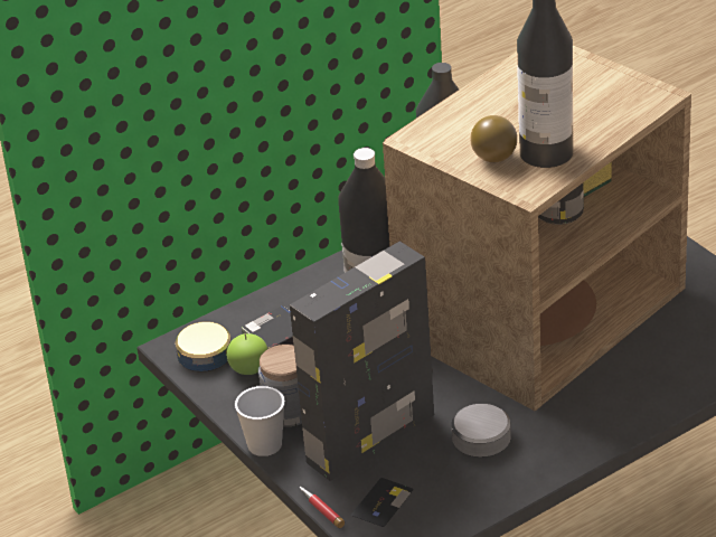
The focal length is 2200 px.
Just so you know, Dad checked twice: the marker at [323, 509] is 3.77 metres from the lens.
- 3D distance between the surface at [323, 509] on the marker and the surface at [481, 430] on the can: 0.32 metres
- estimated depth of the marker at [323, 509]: 3.77 metres
